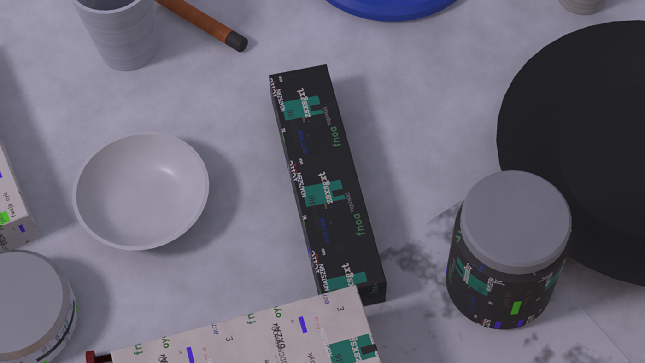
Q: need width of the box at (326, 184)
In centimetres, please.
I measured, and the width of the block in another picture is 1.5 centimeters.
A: 4.9
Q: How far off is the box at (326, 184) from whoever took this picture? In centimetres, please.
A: 82.9
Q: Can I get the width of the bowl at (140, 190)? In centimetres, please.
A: 10.2
